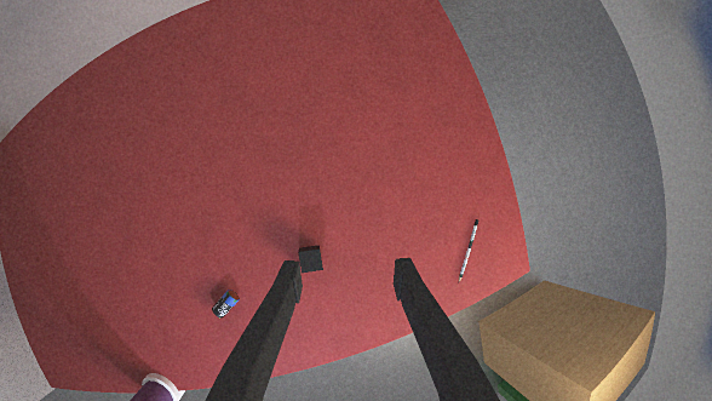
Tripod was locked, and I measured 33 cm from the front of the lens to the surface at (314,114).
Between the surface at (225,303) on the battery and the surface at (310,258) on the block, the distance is 12.3 cm.
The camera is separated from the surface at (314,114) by 33 cm.
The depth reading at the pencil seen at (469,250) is 35.5 cm.
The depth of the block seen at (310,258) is 29.5 cm.
